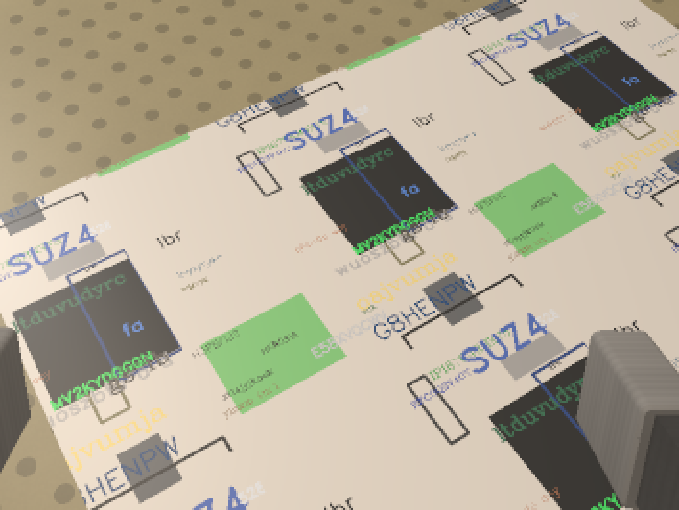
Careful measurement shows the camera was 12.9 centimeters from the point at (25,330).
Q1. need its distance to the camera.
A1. 12.9 centimeters

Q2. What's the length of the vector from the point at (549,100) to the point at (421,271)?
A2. 5.2 centimeters

